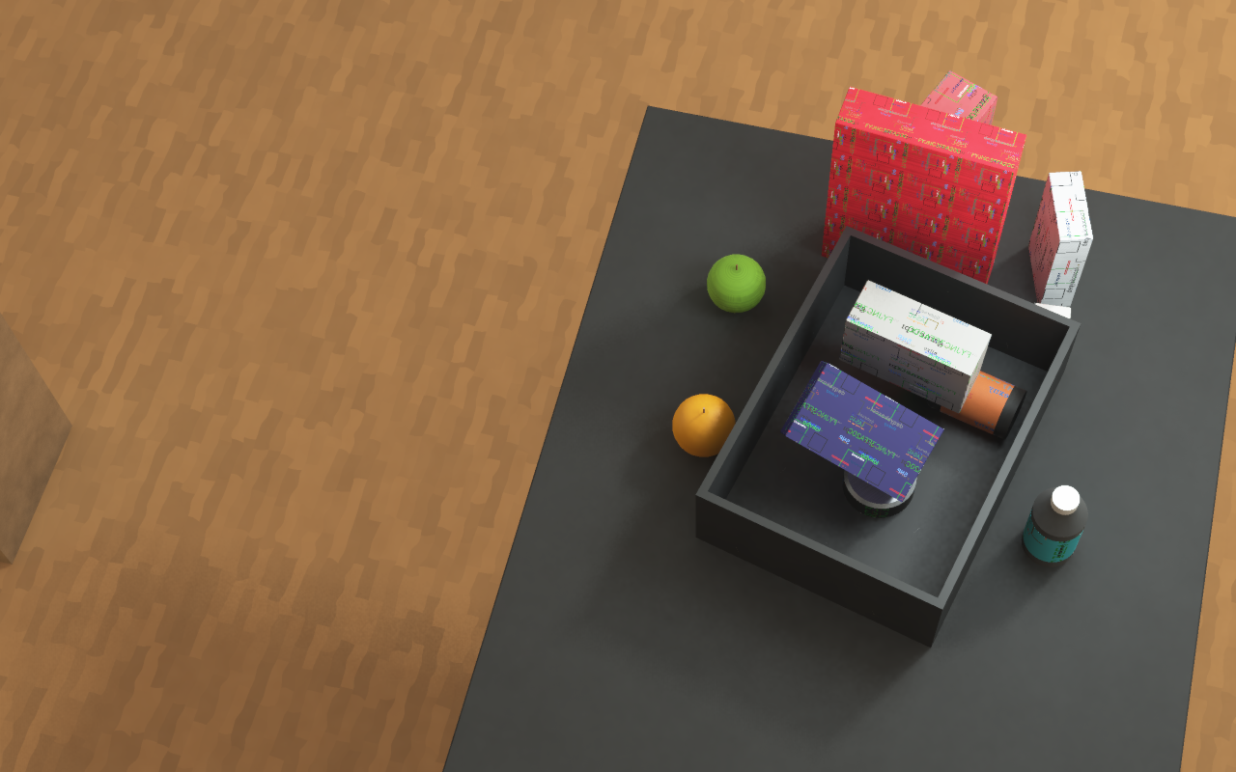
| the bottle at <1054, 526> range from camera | 216 cm |
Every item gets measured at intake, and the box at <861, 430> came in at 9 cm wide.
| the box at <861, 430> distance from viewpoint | 210 cm |
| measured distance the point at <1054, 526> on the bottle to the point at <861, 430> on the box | 23 cm |
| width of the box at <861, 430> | 9 cm |
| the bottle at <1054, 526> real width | 6 cm |
